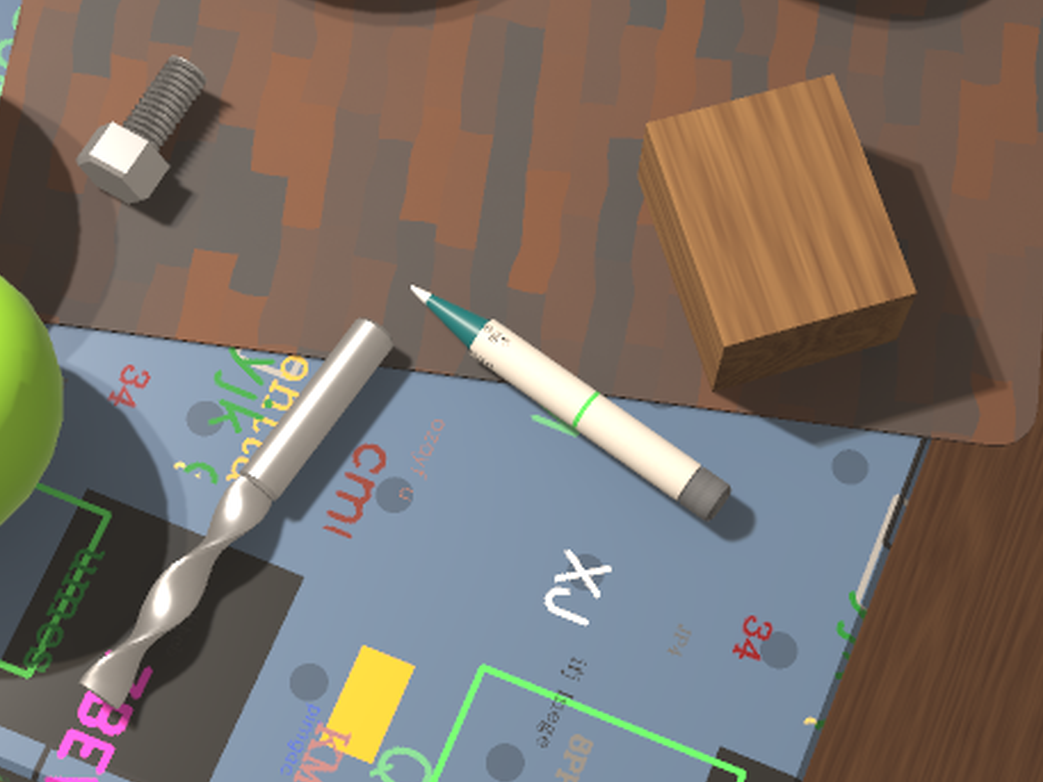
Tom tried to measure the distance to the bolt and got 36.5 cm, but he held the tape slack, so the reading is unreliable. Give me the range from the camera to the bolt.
The bolt has a depth from the camera of 70.6 cm.
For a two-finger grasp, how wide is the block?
Edge to edge, the block spans 5.6 cm.
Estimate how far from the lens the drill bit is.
The z-distance from the camera to the drill bit is 67.9 cm.
